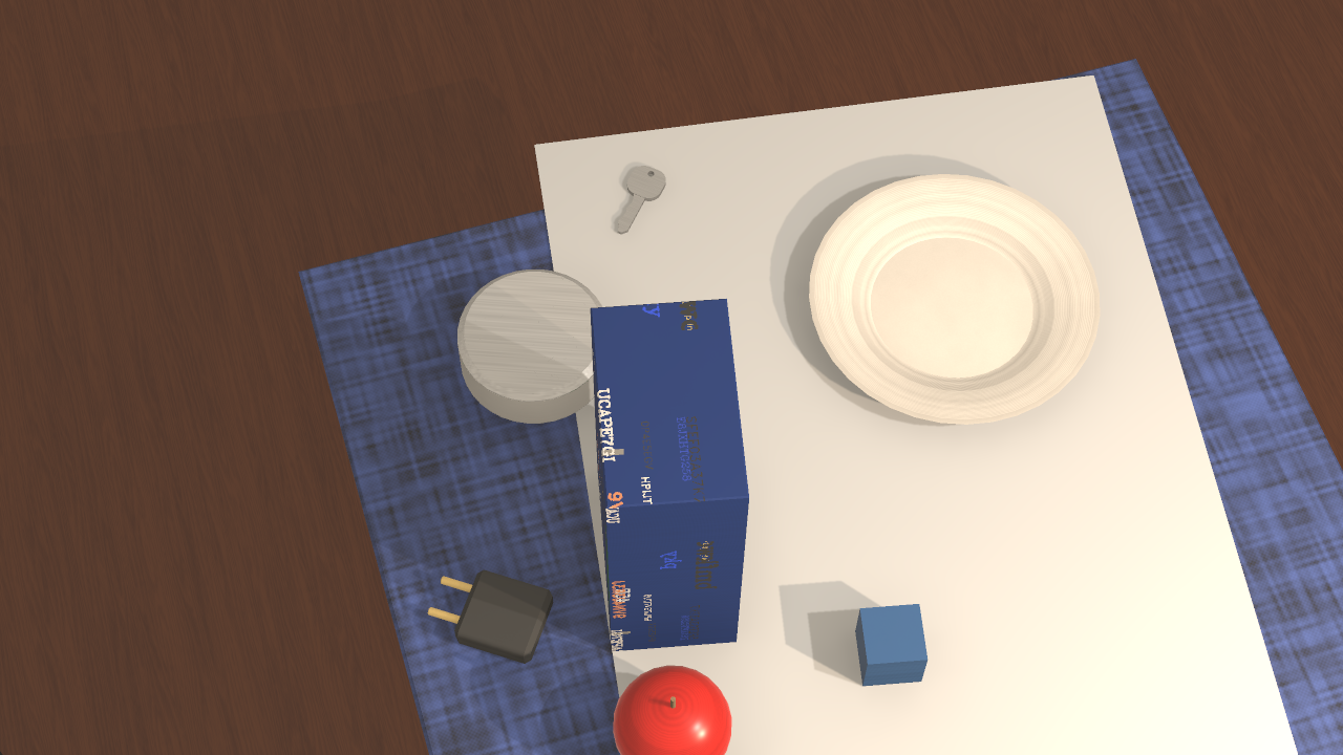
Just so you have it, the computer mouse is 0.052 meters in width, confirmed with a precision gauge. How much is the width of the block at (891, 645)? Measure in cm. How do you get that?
Distance ~ 118.4 cm
Edge pixels: (857, 647), (924, 642)
Size in the image = sqrt((924 - 857)**2 + (647 - 642)**2) = 67 px
Focal length ~ 2270 px
Real size = distance * size in the image / focal length = 118.4 * 67 / 2270 = 3.5 cm
